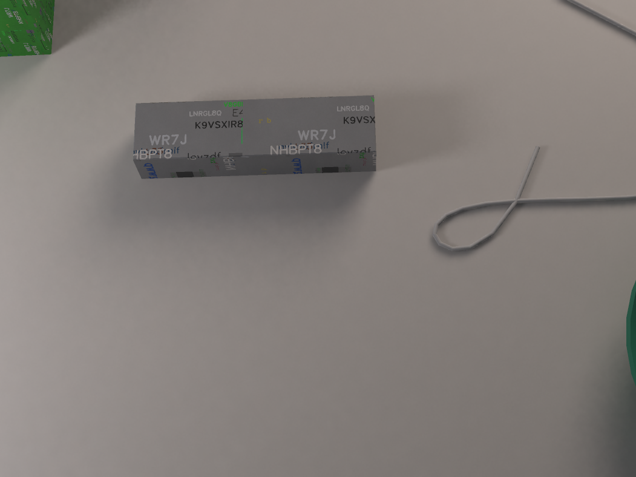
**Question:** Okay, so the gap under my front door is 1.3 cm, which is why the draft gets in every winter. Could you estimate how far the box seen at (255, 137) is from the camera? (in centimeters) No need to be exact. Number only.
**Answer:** 87

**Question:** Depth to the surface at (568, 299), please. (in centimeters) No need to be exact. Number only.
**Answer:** 85

